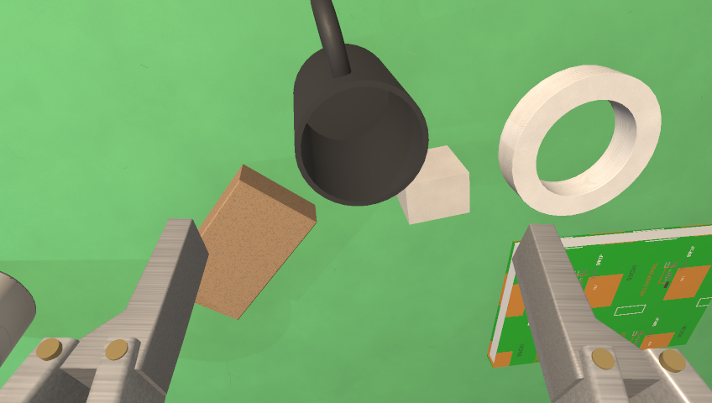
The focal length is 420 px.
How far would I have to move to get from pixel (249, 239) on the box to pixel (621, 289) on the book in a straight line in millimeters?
347
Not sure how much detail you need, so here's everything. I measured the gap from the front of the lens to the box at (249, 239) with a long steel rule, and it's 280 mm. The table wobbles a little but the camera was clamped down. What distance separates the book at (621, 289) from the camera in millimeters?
368
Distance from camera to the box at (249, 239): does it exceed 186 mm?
yes
